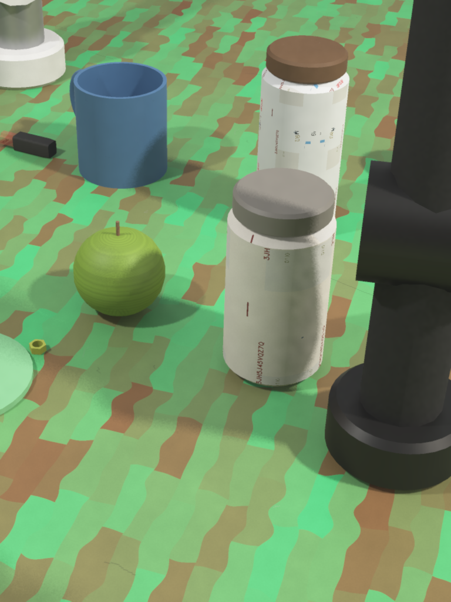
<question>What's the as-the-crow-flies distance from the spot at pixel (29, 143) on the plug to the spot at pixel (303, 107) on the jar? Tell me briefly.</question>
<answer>I'd say 27.6 centimeters.</answer>
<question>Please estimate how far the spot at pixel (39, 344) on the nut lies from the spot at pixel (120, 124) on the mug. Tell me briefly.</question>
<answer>Around 22.4 centimeters, point to point.</answer>
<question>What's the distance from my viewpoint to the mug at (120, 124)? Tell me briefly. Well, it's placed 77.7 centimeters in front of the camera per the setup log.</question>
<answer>It's 77.7 centimeters away.</answer>
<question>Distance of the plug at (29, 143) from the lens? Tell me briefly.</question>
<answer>That's 84.6 centimeters.</answer>
